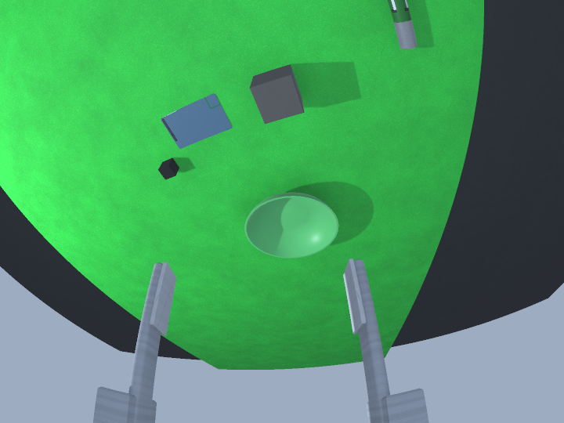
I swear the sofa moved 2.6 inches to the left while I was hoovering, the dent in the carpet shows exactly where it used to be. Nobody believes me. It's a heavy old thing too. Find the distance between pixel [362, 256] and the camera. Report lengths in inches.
21.6

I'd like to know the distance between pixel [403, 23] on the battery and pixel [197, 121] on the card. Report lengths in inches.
10.9

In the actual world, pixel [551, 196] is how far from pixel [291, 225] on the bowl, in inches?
97

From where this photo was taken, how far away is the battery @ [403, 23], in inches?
8.8

